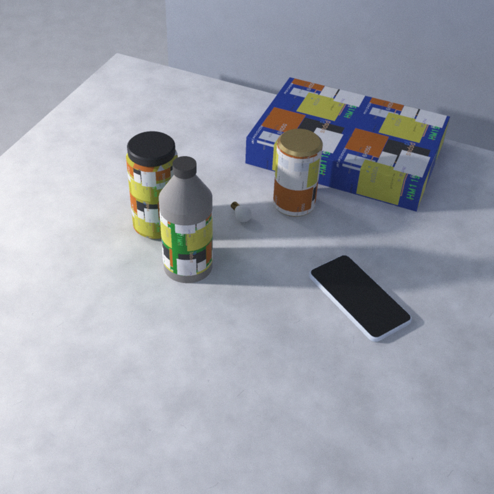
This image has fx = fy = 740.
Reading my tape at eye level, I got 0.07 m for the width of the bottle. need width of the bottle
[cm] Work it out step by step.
Real size ≈ 7.0 cm (from the question)
Answer: 7.0 cm
